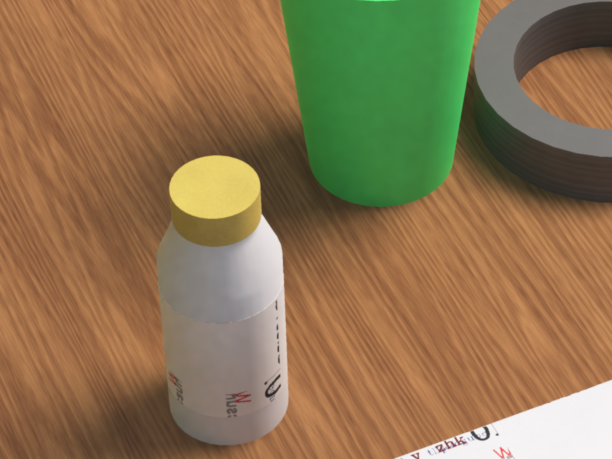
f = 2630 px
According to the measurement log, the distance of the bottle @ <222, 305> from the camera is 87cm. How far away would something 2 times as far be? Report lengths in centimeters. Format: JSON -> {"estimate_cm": 174}
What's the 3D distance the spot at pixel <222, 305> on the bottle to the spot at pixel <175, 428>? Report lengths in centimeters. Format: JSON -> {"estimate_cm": 7.4}
